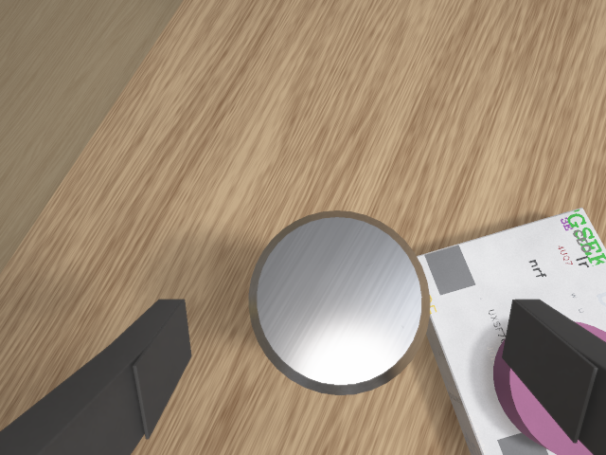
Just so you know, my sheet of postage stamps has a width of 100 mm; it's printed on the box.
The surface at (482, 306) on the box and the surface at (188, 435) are 205 mm apart.
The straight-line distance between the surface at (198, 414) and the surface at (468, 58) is 343 mm.
